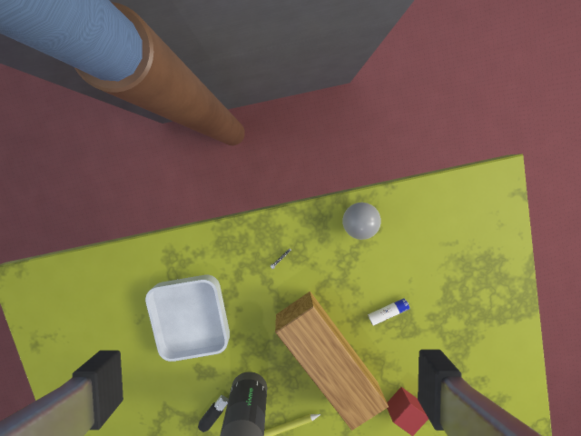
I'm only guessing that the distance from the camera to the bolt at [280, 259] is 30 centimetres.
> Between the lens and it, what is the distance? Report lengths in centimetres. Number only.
40.1
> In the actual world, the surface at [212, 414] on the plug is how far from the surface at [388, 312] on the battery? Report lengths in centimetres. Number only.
25.8
